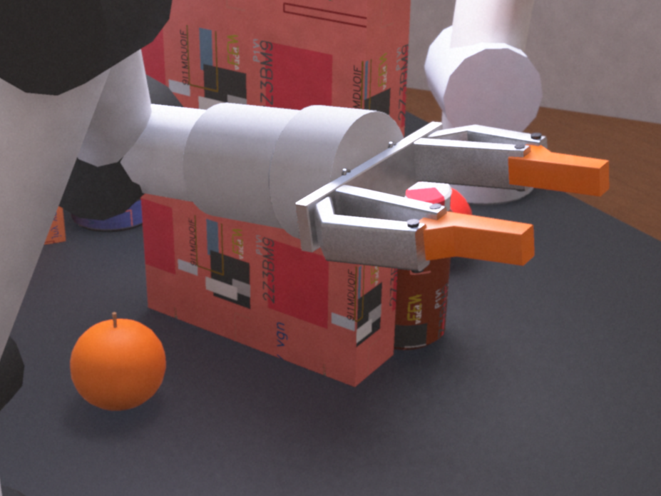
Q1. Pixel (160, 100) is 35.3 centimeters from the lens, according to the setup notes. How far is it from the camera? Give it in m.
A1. 0.353 meters

